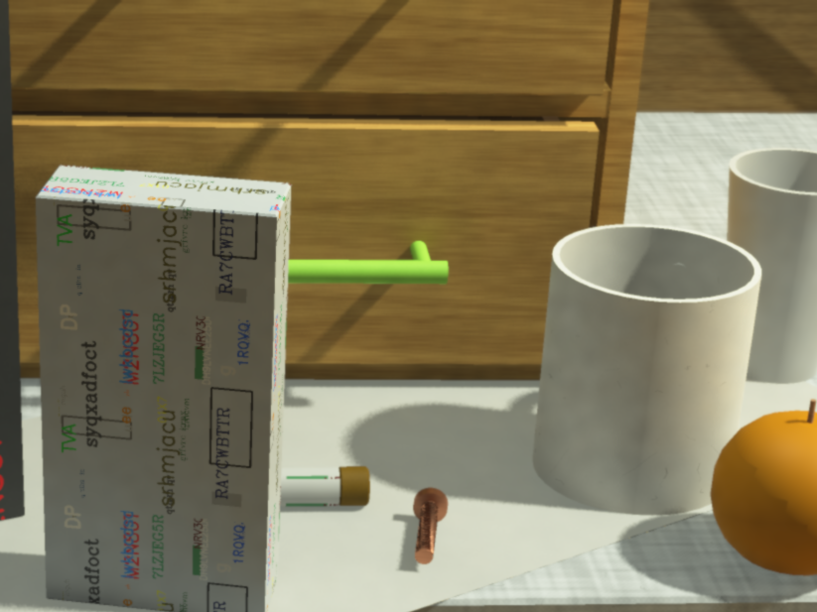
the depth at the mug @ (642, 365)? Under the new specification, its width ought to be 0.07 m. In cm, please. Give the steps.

Actual span ≈ 8.9 cm
Edges: (542, 359), (744, 379)
Apparent span = sqrt((744 - 542)^2 + (379 - 359)^2) = 203 px
Focal length ≈ 2030 px
Depth = focal length * actual span / apparent span = 2030 * 8.9 / 203 = 89.0 cm
